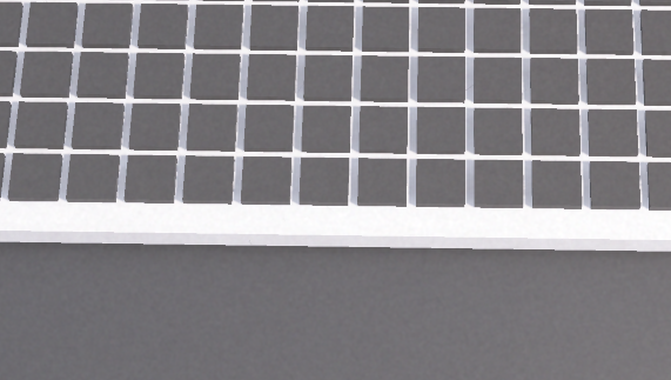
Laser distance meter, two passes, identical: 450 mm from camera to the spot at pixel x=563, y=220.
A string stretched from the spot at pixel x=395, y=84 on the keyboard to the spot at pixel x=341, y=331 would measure 70 mm.
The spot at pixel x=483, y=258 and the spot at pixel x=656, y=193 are 50 mm apart.
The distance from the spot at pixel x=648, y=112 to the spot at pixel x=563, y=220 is 39 mm.
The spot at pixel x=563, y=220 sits 450 mm from the camera.
